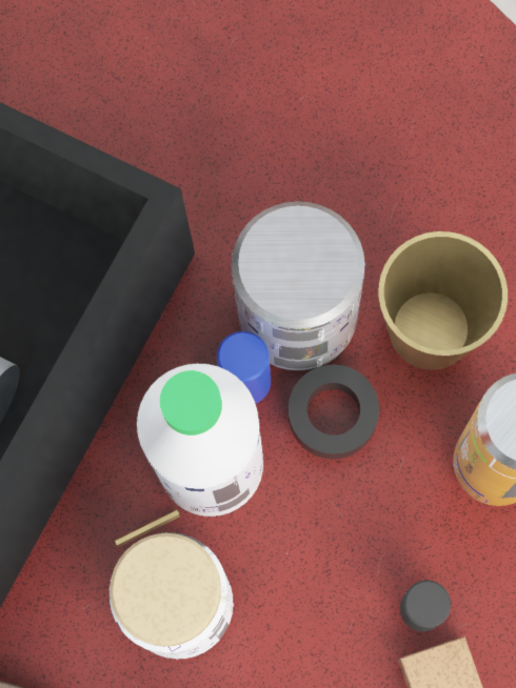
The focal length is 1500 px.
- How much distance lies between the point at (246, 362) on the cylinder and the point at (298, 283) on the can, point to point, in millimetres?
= 61
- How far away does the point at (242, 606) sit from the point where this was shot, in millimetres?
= 890
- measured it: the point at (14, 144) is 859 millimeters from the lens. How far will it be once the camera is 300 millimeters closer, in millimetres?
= 559
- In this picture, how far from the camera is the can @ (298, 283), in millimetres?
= 823
